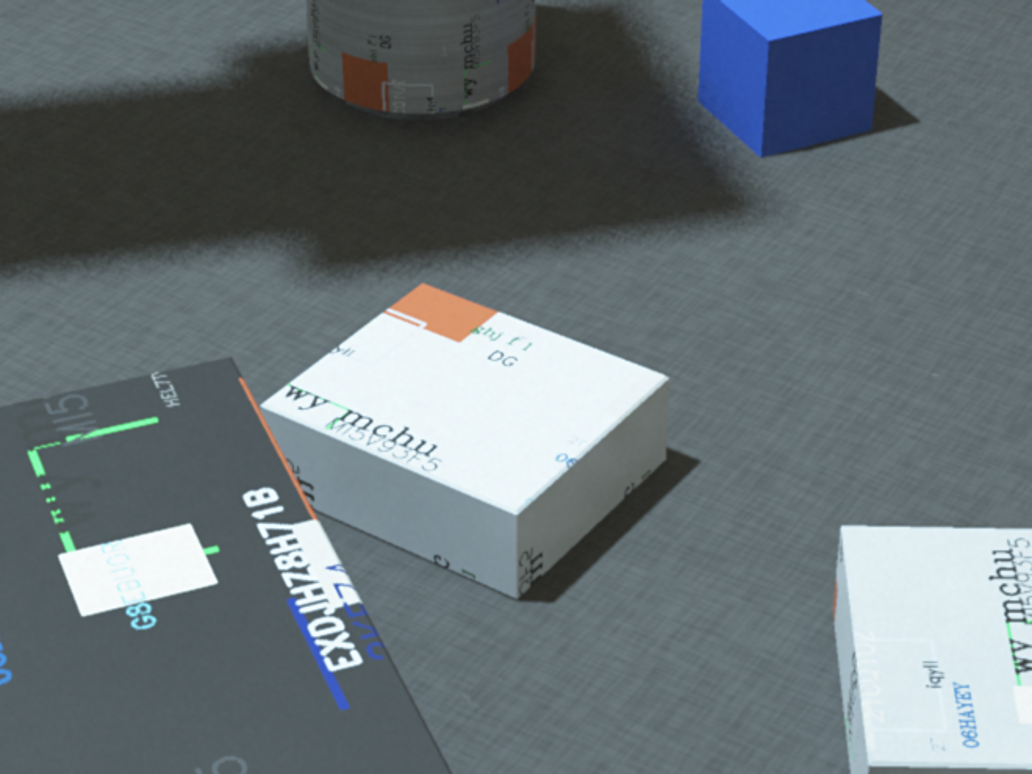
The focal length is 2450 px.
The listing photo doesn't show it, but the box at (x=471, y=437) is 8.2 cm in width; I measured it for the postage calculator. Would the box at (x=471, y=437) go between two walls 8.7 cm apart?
Yes.
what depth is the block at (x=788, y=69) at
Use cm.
72.5 cm.
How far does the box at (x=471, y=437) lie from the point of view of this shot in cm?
58.2 cm.
